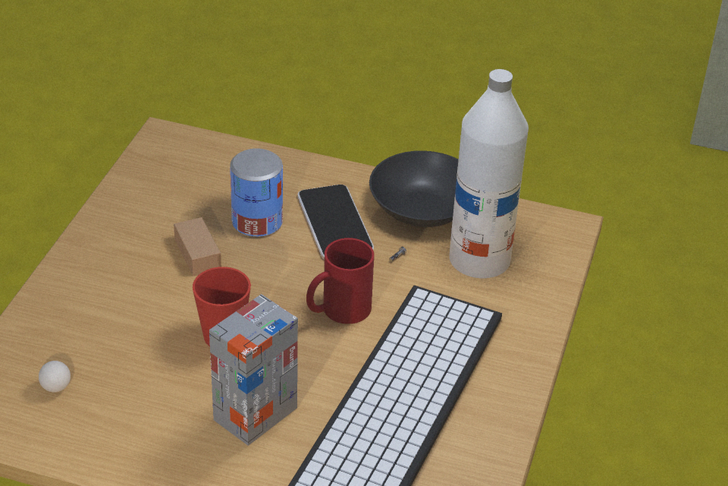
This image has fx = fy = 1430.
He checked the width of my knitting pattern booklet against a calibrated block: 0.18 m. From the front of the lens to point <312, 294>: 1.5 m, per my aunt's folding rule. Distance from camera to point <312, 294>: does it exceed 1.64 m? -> nope
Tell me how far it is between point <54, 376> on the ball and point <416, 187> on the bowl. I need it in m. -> approx. 0.51 m
